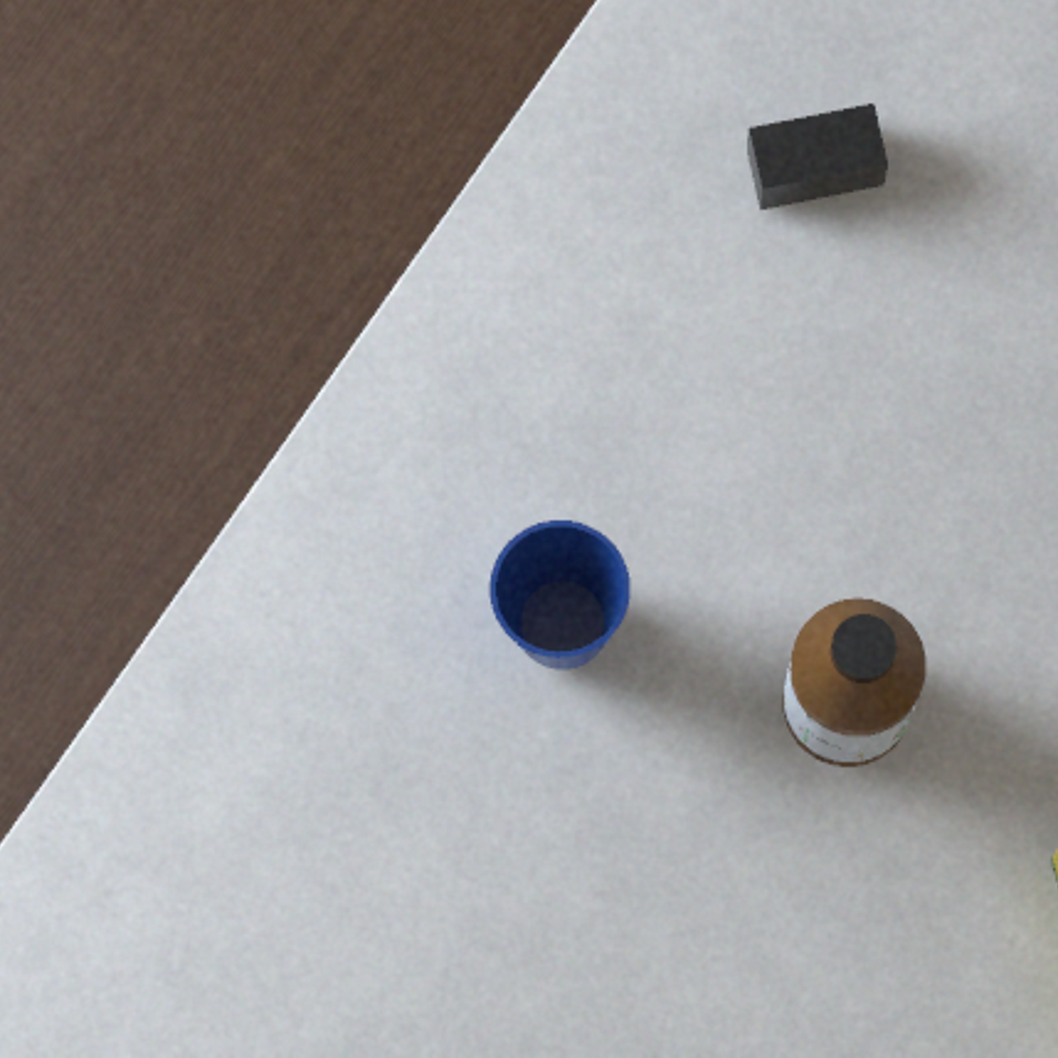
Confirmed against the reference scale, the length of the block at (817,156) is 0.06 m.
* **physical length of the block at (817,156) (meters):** 0.06
